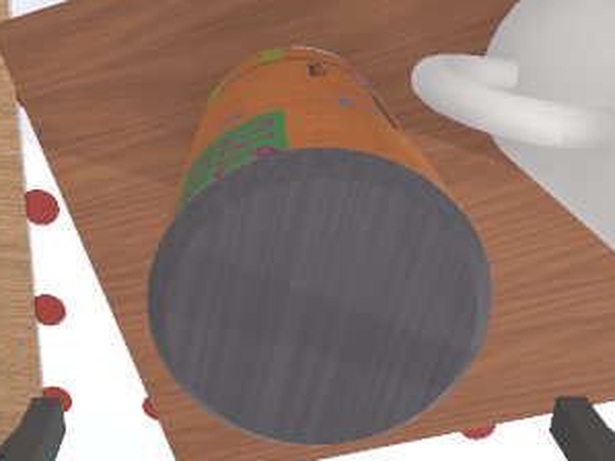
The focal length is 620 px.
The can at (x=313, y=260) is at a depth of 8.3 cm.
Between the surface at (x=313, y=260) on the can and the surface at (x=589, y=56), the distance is 7.1 cm.
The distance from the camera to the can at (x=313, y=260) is 8.3 cm.
